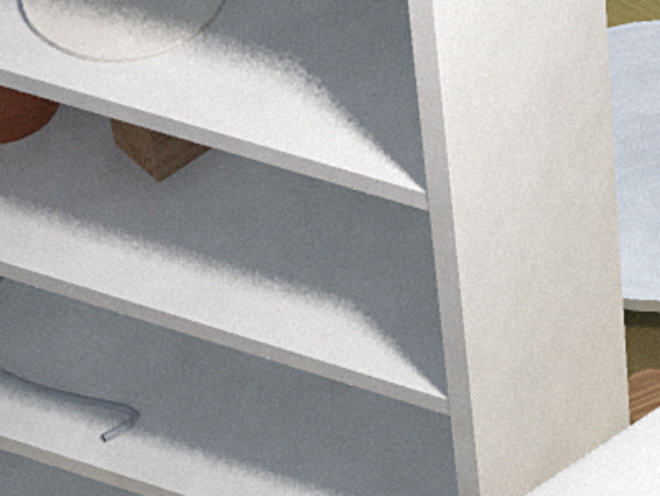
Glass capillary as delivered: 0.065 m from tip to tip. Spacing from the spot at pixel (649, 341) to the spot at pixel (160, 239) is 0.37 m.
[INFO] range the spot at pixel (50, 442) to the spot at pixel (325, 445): 0.12 m
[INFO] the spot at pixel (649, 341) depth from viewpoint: 2.34 m
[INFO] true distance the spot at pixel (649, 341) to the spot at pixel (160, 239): 0.37 m
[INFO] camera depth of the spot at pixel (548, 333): 2.04 m
